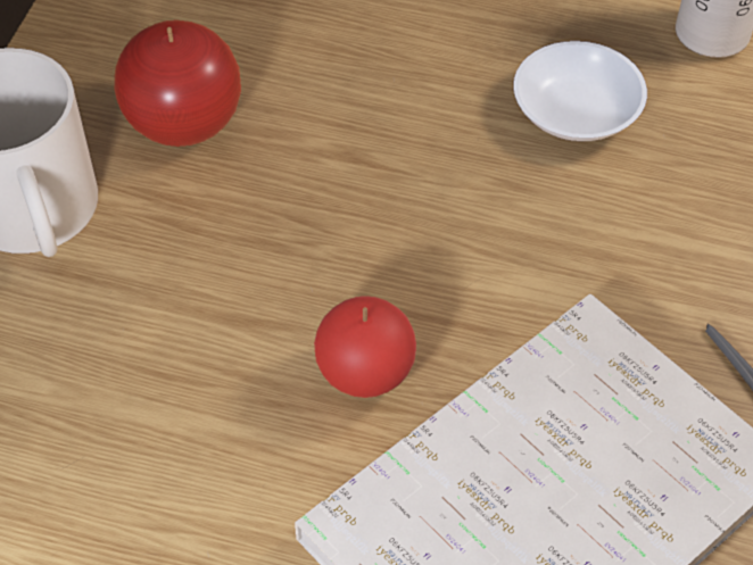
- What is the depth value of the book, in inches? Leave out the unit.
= 30.6
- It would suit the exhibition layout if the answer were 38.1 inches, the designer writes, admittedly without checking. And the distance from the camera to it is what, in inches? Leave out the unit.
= 30.6
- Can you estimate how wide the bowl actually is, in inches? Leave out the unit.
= 3.5
